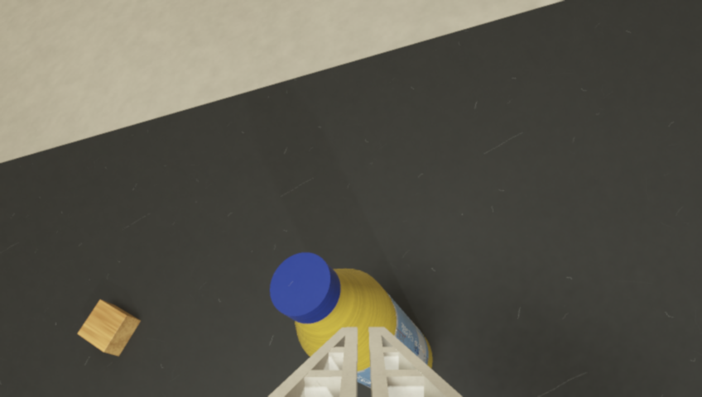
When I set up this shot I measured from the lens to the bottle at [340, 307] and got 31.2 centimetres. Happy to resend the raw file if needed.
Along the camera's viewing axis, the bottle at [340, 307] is 31.2 centimetres out.
